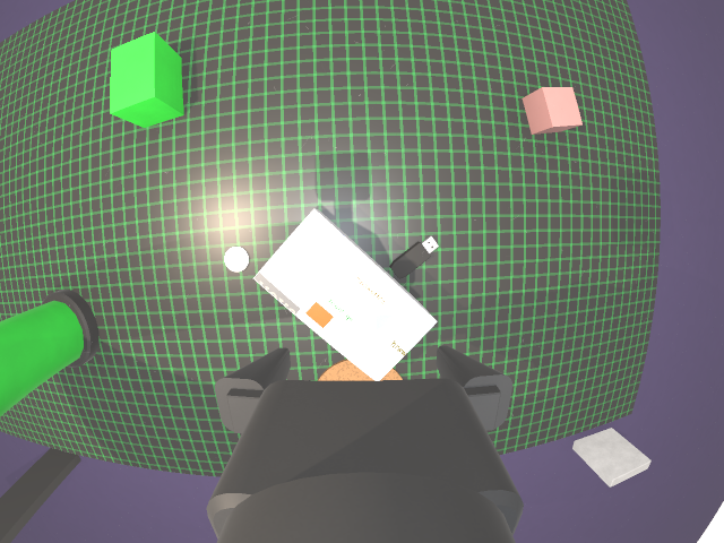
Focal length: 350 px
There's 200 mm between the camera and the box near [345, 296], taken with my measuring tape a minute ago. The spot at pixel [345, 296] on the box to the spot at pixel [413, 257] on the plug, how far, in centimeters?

7.1 cm

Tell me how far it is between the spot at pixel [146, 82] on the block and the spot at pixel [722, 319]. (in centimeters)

216.8 cm

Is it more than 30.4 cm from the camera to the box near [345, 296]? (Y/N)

N

